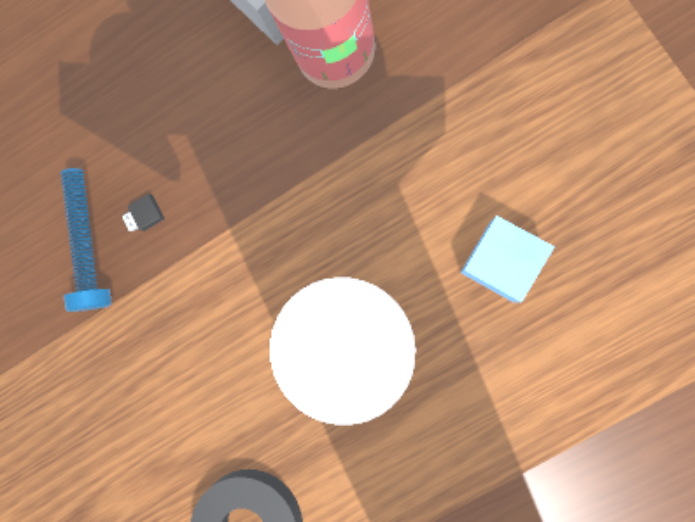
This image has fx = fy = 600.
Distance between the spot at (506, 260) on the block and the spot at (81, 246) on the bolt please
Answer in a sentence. It comes to 0.281 m.
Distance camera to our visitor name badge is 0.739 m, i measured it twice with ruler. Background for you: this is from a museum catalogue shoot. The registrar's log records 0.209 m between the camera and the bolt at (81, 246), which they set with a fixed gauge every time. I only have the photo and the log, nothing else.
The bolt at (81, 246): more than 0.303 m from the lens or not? No.
